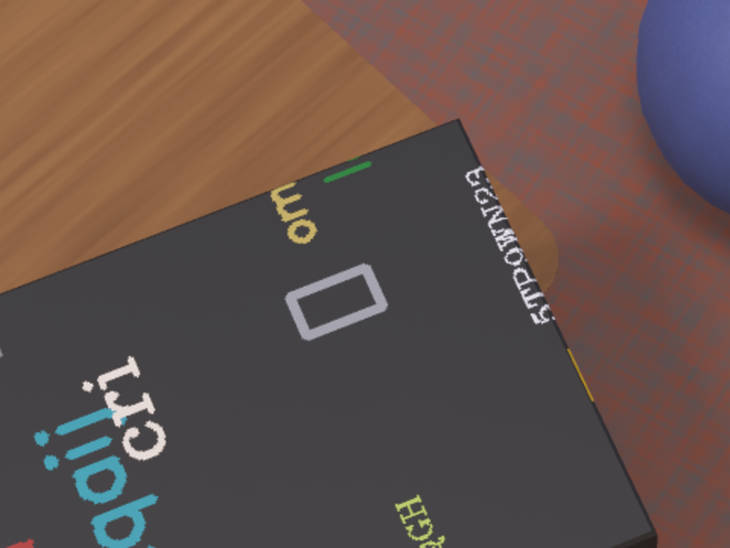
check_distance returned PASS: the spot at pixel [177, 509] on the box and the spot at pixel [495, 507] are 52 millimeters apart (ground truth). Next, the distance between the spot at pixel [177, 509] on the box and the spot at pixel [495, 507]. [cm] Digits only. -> 5.2
